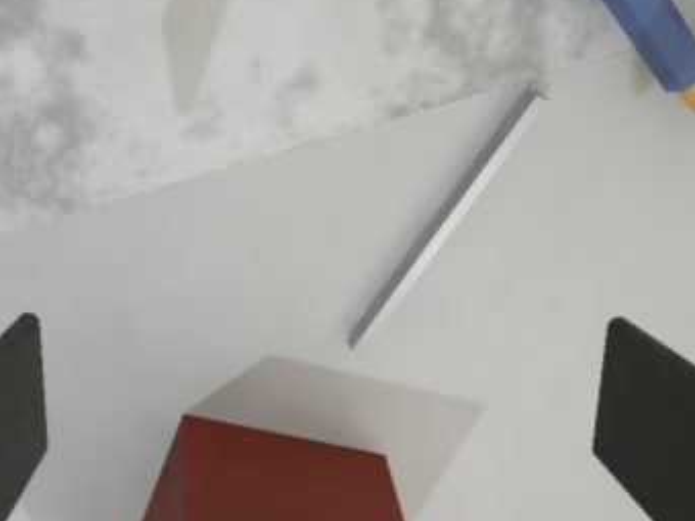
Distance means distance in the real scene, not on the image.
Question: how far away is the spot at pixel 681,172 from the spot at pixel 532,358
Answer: approx 60 mm

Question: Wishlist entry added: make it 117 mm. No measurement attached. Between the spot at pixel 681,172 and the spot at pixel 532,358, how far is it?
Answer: Looks like 60 mm.

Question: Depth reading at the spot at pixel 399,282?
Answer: About 208 mm.

